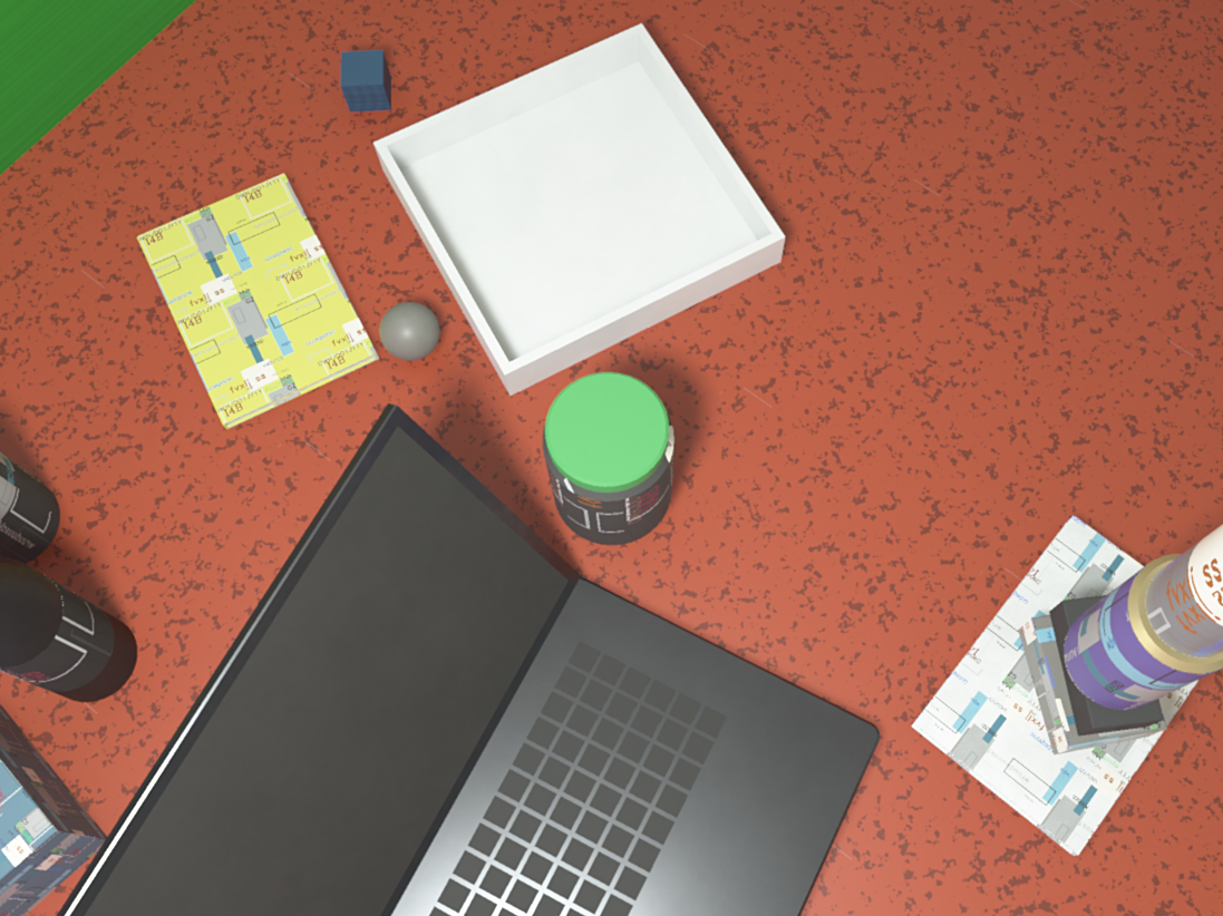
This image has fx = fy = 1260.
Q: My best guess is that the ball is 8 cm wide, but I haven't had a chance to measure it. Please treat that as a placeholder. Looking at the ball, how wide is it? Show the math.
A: Distance from the camera ≈ 90.4 cm
Edge pixels: (379, 331), (439, 331)
Apparent size = 439 - 379 = 60 px
True size = distance from the camera · apparent size / focal length = 90.4 · 60 / 1260 = 4.3 cm
